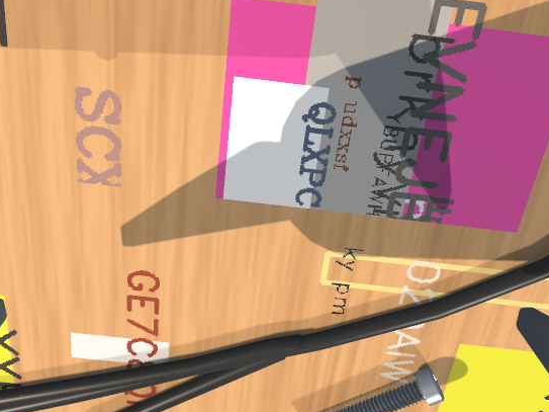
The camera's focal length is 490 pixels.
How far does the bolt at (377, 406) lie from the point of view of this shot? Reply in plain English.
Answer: Close to 5.3 inches.
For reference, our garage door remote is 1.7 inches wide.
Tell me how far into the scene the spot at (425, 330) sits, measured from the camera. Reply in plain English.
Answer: About 5.2 inches from the camera.
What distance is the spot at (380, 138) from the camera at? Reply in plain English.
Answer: It's 4.4 inches away.
